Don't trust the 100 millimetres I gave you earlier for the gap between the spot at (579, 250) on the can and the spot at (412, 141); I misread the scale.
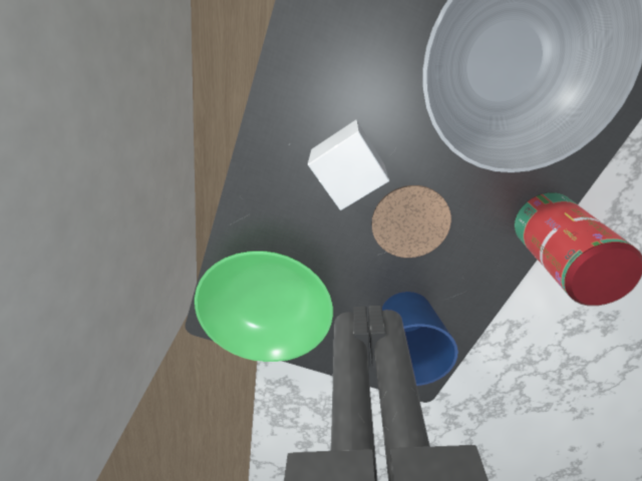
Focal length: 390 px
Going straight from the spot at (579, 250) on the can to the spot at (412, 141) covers 183 millimetres.
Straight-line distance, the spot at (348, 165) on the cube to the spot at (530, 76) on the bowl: 192 millimetres.
